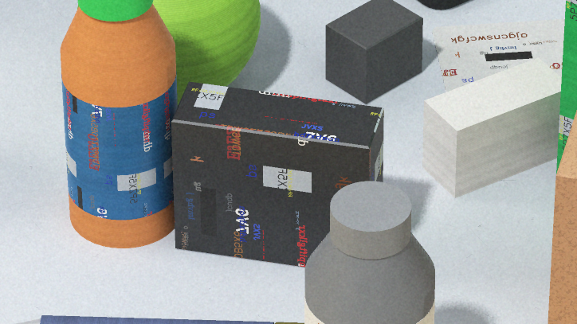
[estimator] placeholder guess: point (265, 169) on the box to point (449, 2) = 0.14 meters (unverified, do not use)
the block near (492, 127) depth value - 1.4 meters
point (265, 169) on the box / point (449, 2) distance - 0.2 meters
